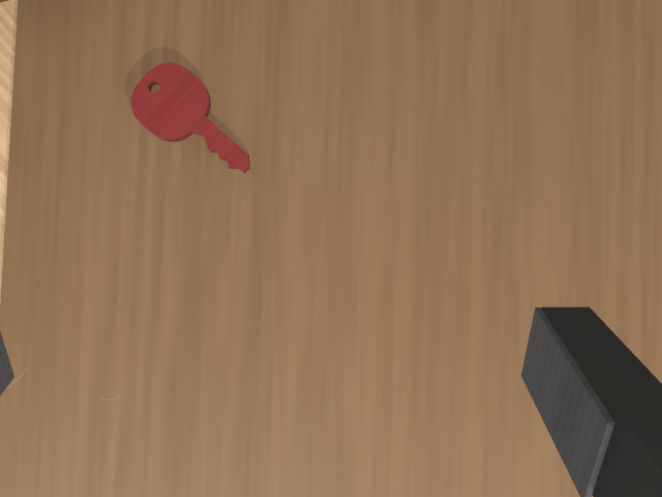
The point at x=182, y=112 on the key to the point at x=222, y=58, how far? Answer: 2.4cm
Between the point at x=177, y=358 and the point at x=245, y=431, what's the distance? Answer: 3.3cm
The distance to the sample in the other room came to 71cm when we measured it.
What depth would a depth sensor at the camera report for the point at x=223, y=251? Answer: 18.6cm
